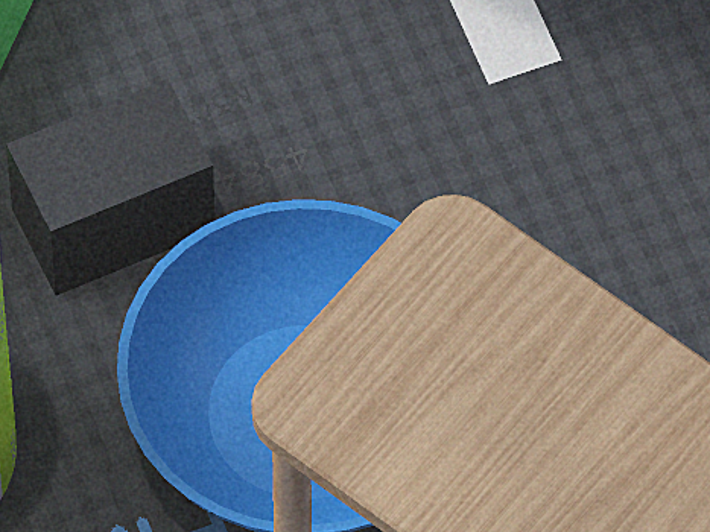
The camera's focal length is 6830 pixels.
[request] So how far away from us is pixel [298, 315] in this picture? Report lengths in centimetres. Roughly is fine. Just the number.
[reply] 203
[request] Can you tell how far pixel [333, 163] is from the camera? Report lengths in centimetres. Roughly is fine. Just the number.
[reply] 206
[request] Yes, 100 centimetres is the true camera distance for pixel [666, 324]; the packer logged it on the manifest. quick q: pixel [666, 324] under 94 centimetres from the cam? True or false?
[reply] false
